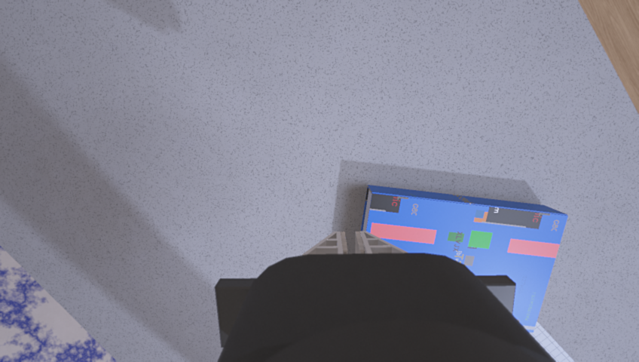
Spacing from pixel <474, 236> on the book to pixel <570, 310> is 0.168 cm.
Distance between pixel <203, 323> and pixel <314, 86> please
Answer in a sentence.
The distance is about 0.288 m.
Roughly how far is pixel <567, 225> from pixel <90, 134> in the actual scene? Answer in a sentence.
The distance is about 0.495 m.
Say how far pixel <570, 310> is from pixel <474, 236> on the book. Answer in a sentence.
About 0.168 m, going by the photo. Is 0.168 cm a typo?
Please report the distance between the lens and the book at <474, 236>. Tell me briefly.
Depth: 0.284 m.
